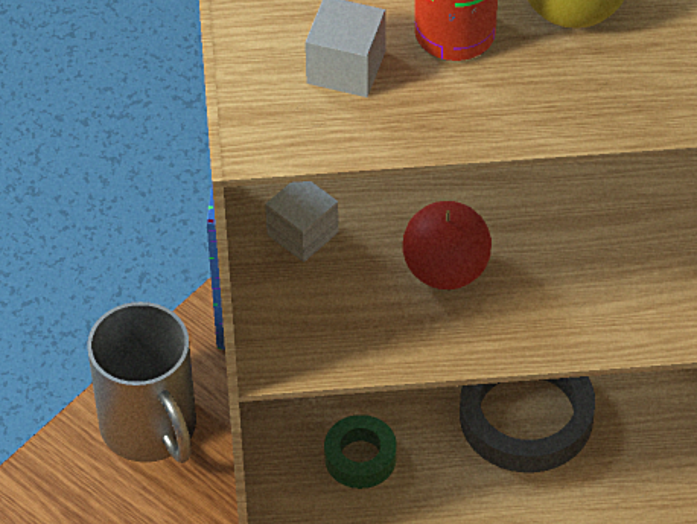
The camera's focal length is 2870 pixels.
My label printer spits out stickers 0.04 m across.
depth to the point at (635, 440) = 2.27 m
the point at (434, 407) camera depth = 2.29 m
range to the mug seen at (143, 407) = 2.21 m
